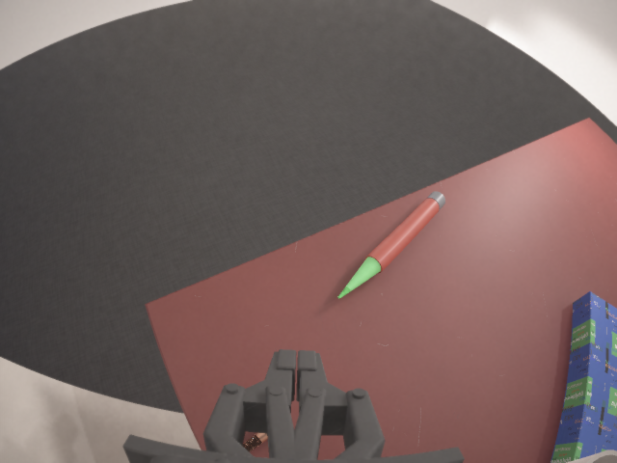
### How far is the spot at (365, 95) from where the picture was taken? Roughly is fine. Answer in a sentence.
In camera coordinates, the spot at (365, 95) has a depth of 69 inches.

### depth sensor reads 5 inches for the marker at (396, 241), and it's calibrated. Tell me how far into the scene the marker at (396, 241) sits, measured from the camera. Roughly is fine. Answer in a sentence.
The range from the camera to the marker at (396, 241) is 5 inches.

